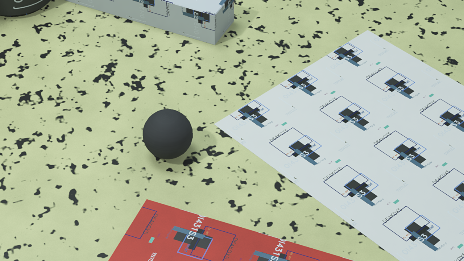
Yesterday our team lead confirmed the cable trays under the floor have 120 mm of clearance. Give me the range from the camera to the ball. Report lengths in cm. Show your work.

Physical size ≈ 4.2 cm
Edges: (143, 134), (192, 134)
Size in the image = 192 - 143 = 49 px
Focal length ≈ 930 px
Distance = focal length · physical size / size in the image = 930 · 4.2 / 49 = 79.7 cm
